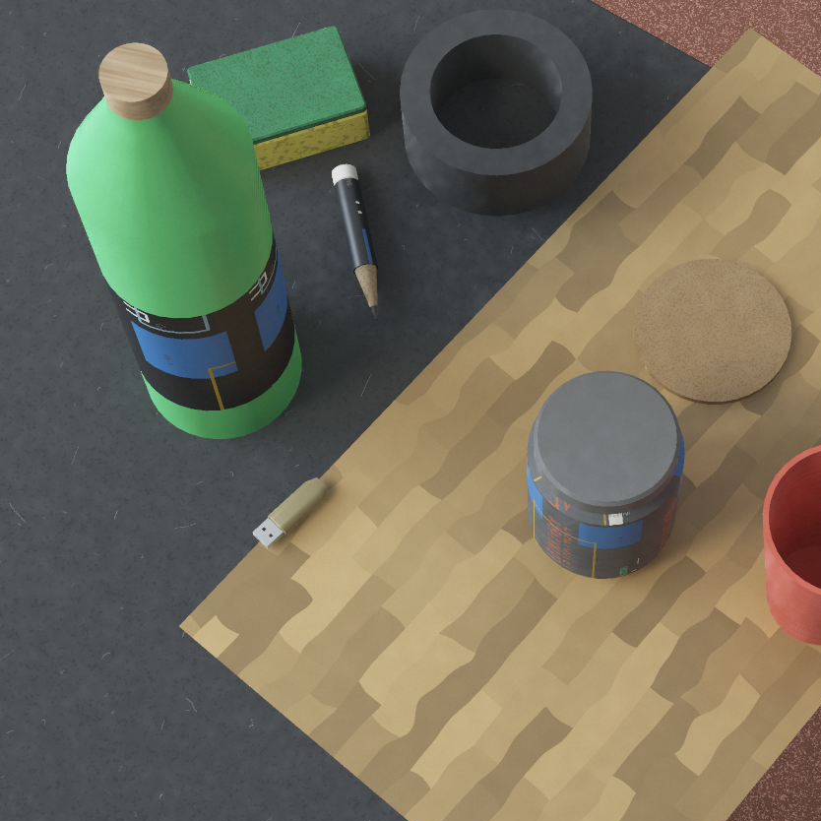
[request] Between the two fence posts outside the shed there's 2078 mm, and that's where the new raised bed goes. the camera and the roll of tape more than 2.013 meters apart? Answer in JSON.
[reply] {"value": false}
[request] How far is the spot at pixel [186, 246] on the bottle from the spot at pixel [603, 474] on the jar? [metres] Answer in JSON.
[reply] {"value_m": 0.239}
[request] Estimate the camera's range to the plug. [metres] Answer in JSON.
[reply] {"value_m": 1.226}
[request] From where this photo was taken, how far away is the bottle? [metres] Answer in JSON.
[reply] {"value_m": 1.045}
